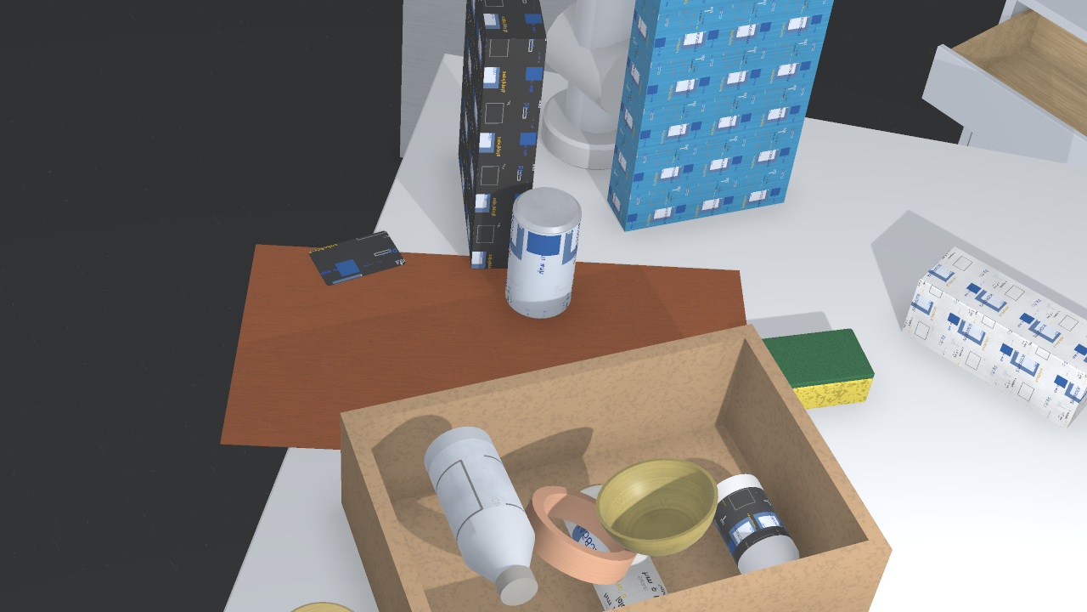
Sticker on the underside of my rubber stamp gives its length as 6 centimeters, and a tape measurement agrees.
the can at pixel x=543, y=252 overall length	13 centimeters.
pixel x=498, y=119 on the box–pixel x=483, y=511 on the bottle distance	42 centimeters.
